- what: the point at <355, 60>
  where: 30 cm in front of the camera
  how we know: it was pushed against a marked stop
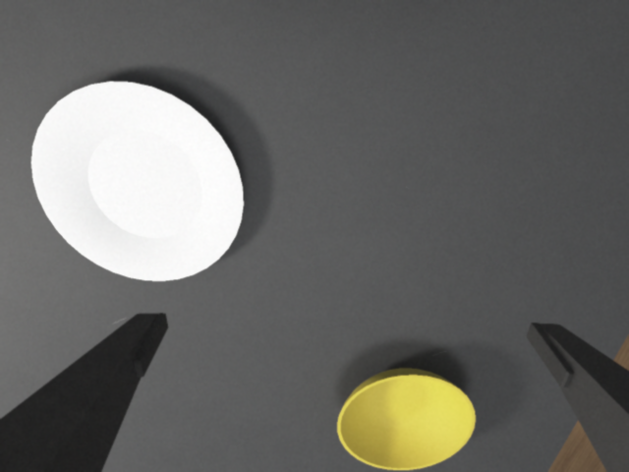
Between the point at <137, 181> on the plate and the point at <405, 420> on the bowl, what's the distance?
38.8 cm
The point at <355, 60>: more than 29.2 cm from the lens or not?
yes
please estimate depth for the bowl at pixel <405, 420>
46.2 cm
